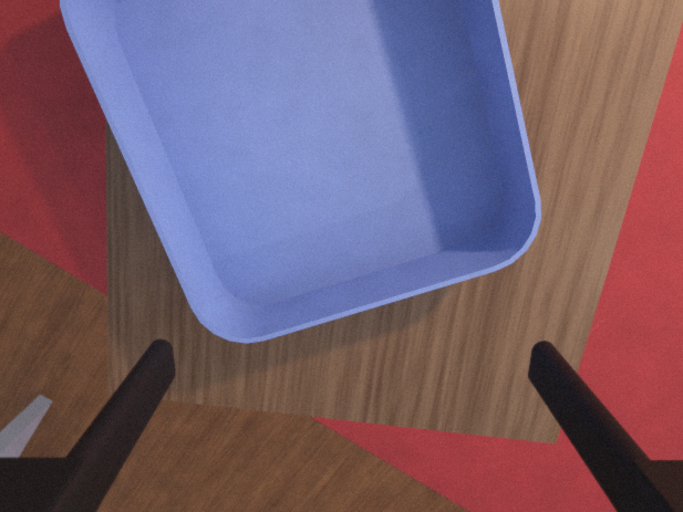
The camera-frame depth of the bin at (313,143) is 36.3 centimetres.
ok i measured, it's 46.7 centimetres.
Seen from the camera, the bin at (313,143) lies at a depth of 46.7 centimetres.
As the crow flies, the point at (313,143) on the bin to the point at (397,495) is 166.8 centimetres.
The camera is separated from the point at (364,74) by 44.9 centimetres.
